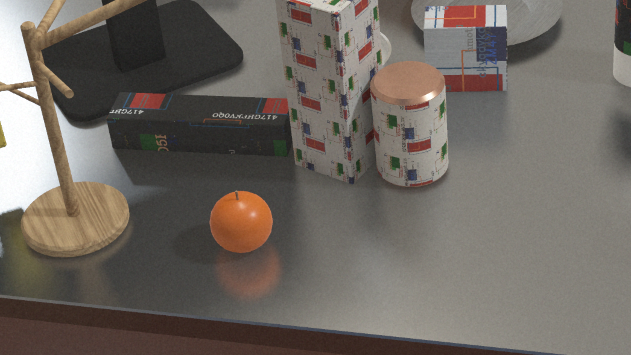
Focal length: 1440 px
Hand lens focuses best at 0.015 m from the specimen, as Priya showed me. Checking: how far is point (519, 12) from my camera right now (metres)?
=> 1.69 m
